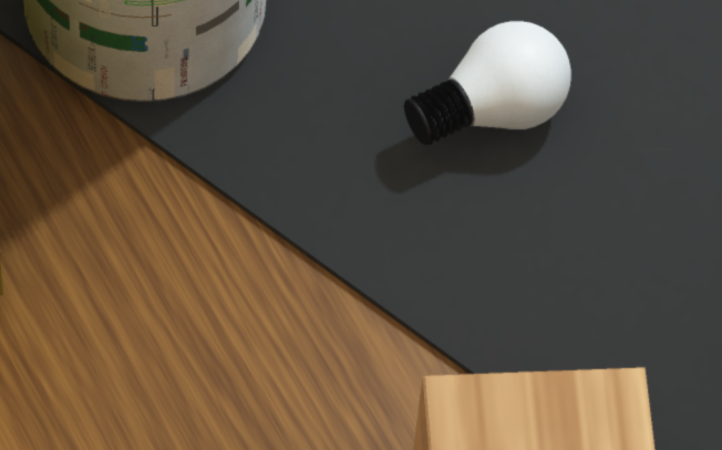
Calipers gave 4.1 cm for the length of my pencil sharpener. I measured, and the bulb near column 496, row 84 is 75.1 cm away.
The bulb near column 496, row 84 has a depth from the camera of 75.1 cm.
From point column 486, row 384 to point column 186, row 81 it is 10.4 cm.
